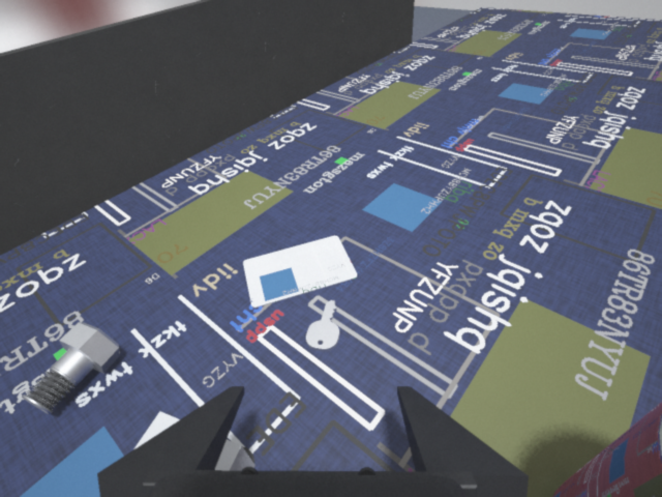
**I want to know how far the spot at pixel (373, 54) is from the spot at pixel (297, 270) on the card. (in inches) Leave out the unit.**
33.2

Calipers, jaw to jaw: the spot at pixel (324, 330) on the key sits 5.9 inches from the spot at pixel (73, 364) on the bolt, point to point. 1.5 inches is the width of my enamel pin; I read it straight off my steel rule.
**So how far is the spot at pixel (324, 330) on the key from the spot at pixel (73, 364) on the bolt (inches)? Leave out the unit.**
5.9

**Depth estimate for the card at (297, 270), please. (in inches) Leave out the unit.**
11.3

